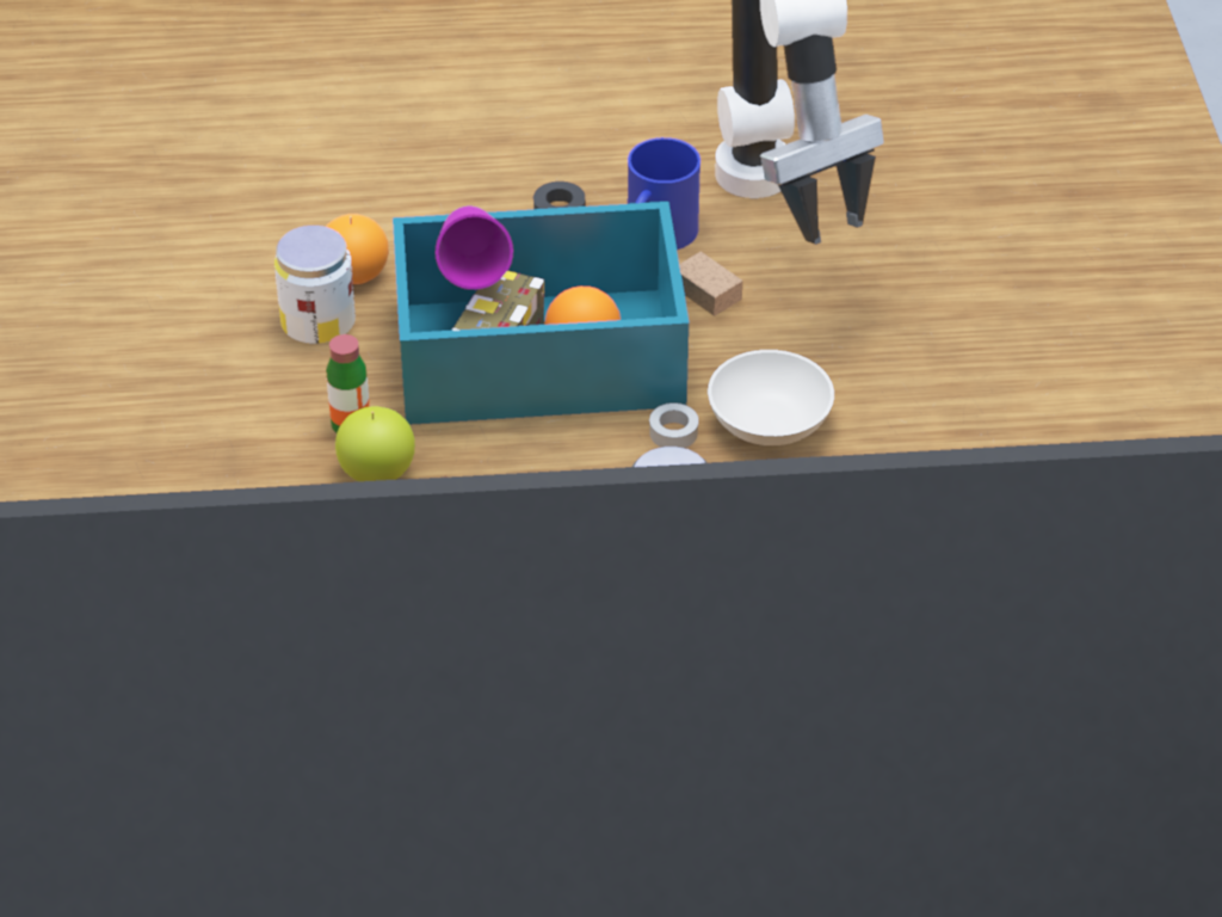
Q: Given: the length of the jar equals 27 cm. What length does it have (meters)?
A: 0.27
